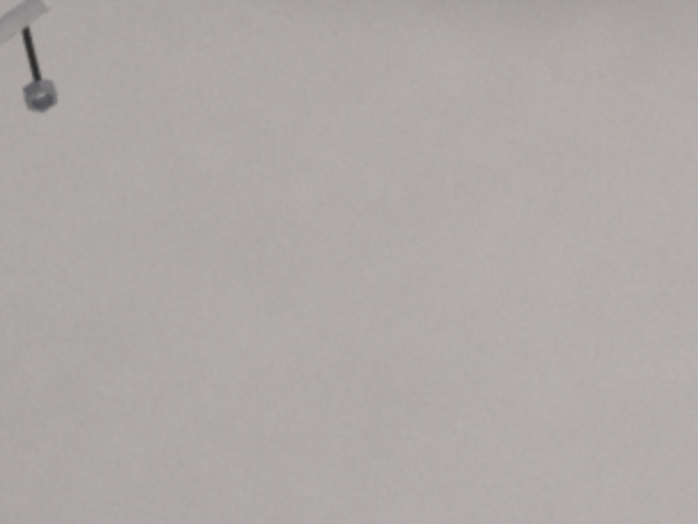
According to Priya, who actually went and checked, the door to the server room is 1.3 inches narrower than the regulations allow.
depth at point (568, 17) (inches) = 47
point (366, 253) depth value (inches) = 45
